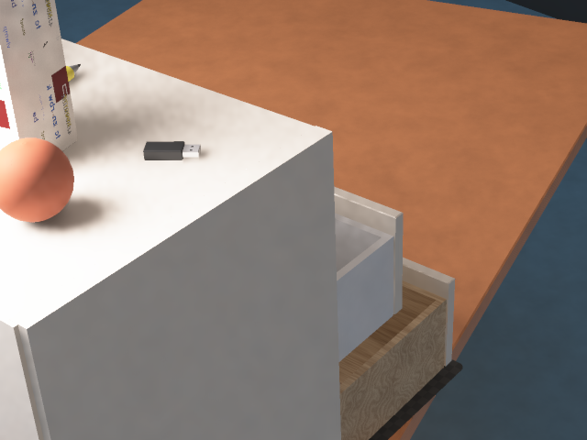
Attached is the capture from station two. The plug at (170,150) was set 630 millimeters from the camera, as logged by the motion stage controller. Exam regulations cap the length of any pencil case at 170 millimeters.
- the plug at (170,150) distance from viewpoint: 630 millimeters
